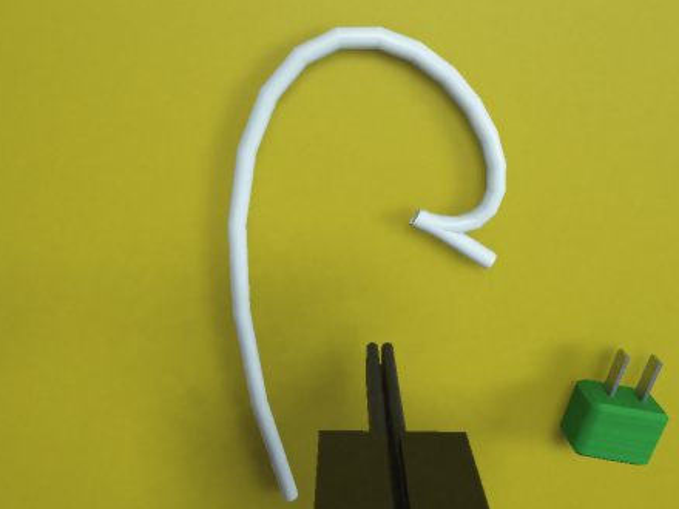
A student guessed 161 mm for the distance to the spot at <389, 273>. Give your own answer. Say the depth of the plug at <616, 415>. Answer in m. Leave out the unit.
0.212
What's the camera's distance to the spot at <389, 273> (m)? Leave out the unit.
0.216
